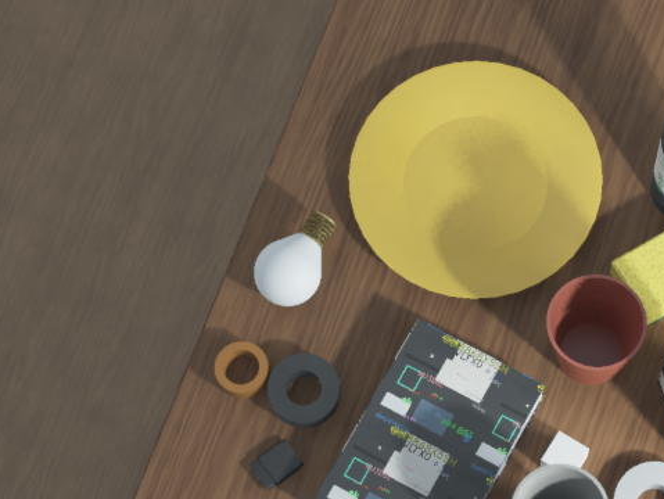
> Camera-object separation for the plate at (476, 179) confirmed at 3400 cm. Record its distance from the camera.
It looks closer to 191 cm, so I'd double-check that 3400 cm.
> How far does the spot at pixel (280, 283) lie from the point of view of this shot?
Approximately 184 cm
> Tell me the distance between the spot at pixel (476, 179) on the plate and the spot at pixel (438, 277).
Approximately 10 cm
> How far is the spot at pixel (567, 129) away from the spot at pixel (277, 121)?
Approximately 78 cm
